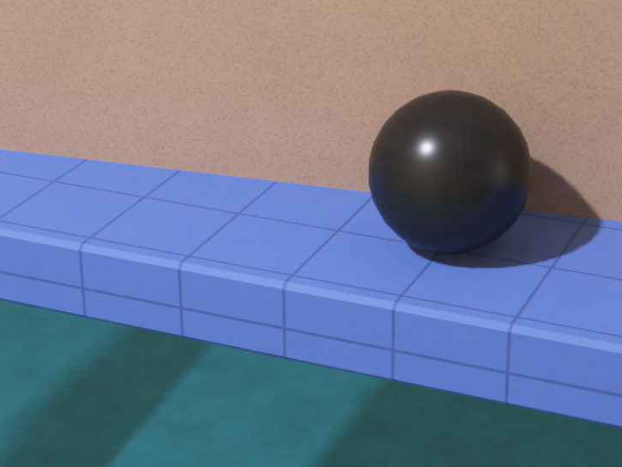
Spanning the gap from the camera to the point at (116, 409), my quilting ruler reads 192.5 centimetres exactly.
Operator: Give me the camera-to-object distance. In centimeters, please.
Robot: 192.5 centimetres
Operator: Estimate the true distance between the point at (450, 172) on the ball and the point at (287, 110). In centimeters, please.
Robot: 10.2 centimetres
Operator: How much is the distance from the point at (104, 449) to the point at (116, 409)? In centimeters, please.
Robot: 8.7 centimetres
